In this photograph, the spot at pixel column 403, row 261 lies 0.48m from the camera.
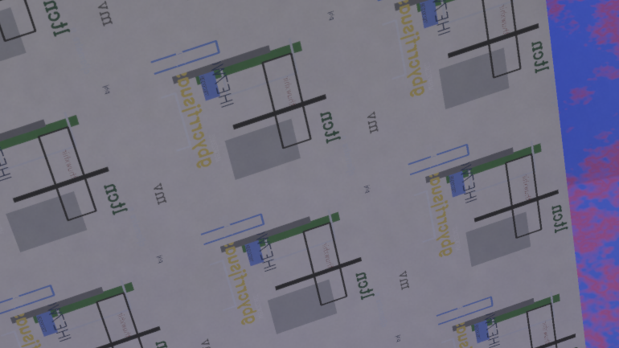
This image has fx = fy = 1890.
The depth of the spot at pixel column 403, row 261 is 0.48m.
